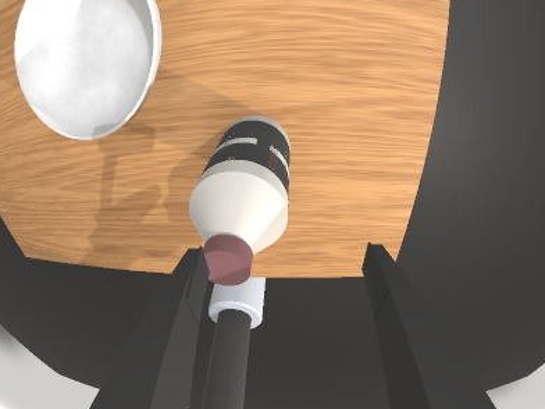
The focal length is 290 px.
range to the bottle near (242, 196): 6.7 in
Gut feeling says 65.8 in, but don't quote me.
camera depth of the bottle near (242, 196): 6.7 in
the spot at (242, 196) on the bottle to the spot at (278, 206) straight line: 1 in
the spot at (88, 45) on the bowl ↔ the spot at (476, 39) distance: 40.2 in
